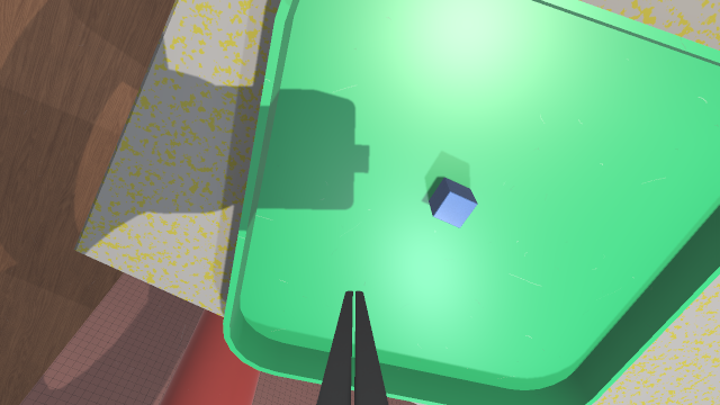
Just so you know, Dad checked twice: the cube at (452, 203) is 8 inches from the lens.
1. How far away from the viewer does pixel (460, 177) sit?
That's 8.4 inches.
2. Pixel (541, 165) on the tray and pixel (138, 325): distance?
21.9 inches
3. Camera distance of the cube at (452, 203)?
8 inches from the camera.
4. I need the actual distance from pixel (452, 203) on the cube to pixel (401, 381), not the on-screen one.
5.9 inches
